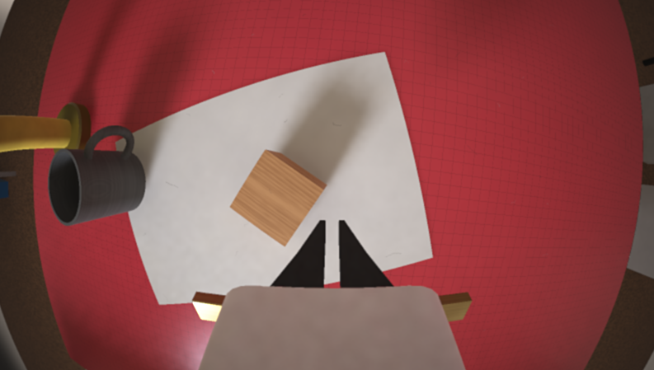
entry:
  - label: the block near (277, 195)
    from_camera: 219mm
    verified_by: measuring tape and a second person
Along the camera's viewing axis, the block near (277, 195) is 219mm out.
